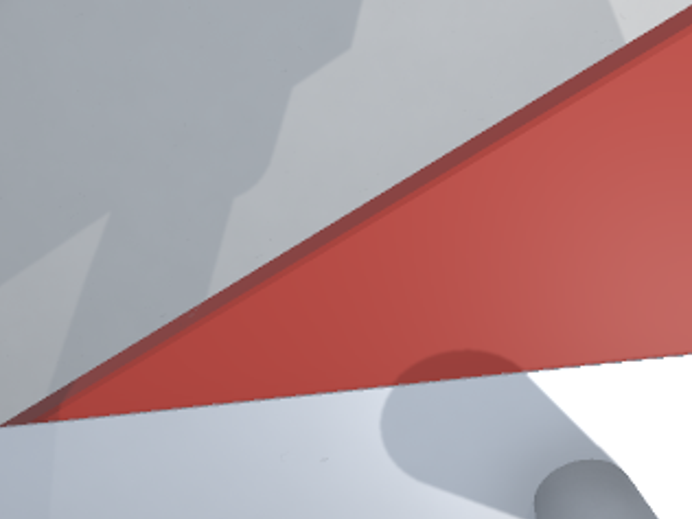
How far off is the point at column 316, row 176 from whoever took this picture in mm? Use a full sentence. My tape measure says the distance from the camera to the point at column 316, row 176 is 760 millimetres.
The range from the camera to the point at column 316, row 176 is 760 millimetres.
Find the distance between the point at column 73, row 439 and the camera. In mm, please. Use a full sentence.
The camera depth at the point at column 73, row 439 is 226 millimetres.
